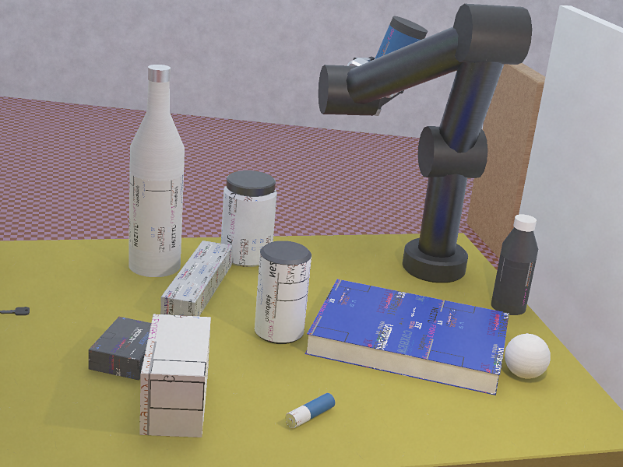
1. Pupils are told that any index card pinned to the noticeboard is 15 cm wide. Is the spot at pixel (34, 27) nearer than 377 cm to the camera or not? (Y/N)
N
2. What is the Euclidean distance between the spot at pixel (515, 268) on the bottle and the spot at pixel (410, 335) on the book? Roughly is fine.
Roughly 21 cm.
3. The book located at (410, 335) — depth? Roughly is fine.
Somewhere near 121 cm.
